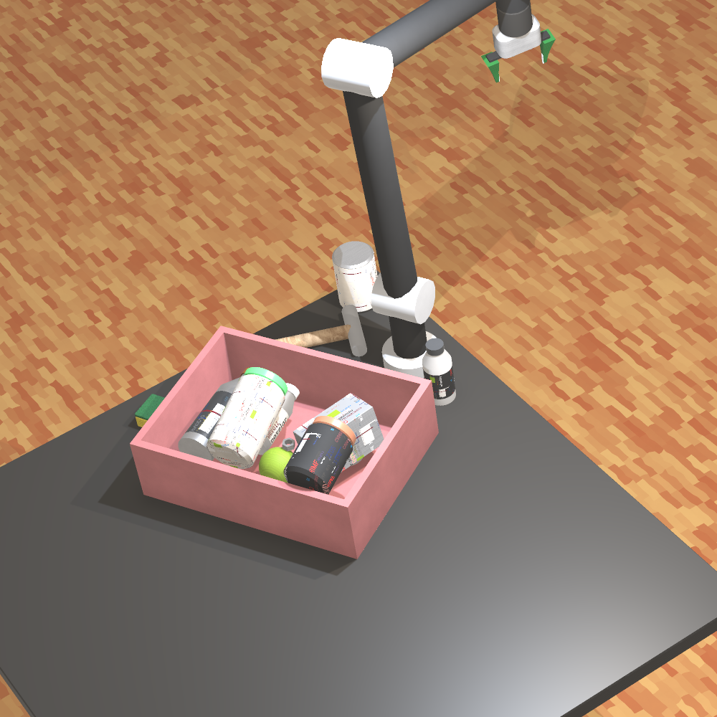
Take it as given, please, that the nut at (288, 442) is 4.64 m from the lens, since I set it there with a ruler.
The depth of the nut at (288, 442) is 4.64 m.
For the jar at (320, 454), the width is 0.1 m.
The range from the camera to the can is 4.97 m.
